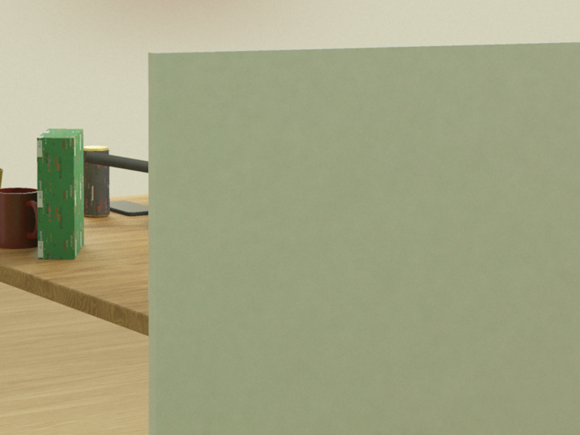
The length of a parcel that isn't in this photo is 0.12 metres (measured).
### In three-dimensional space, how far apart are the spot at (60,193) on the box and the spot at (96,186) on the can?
0.46 metres.

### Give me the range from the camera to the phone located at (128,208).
3.41 metres.

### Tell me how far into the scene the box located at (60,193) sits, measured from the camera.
2.87 metres.

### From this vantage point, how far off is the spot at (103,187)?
3.34 metres.

